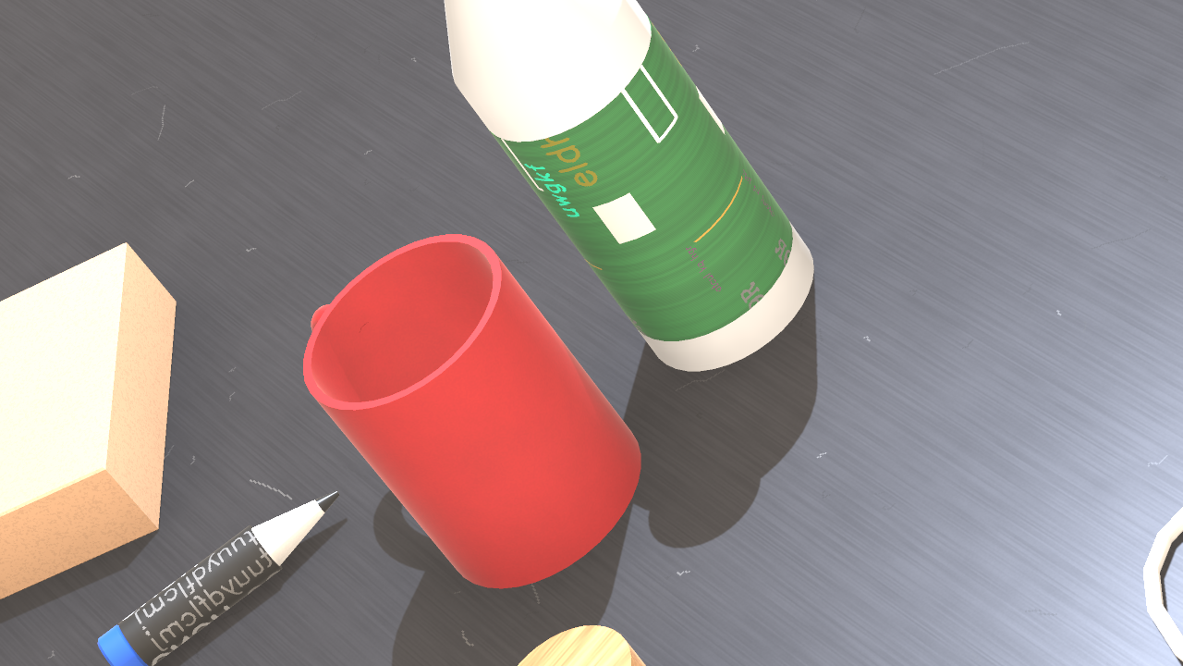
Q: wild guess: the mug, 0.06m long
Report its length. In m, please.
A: about 0.11m
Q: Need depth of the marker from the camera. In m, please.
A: about 1.35m
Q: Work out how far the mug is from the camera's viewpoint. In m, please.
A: about 1.25m
